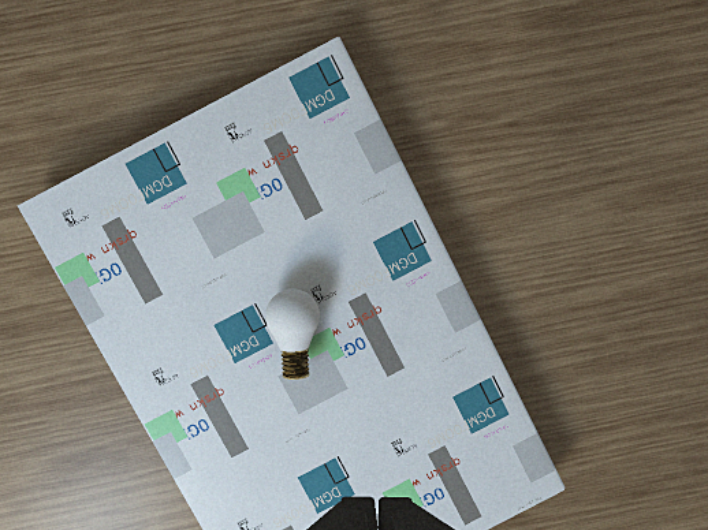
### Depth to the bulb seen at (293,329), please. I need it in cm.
23.8 centimeters

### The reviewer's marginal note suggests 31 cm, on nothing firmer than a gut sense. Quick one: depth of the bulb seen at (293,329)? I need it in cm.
23.8 centimeters

